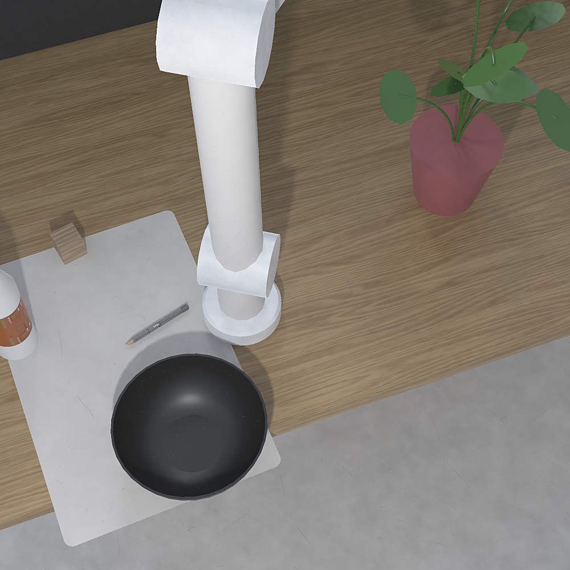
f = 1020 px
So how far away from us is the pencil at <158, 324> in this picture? ~141.9 cm
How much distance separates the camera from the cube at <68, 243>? ~145.2 cm
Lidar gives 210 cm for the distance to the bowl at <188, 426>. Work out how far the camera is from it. 210 cm
